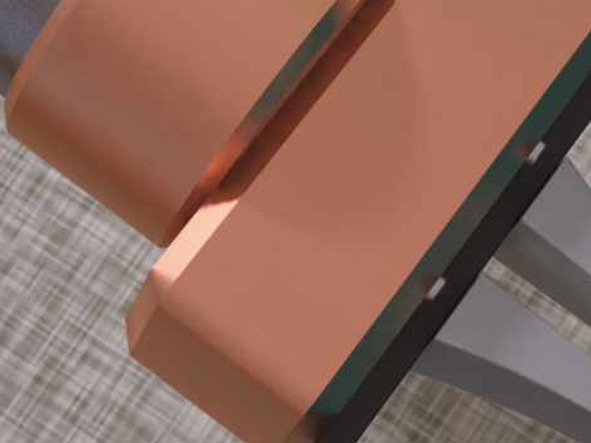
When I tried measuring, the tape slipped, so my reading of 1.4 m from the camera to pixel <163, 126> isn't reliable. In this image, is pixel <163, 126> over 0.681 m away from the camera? no
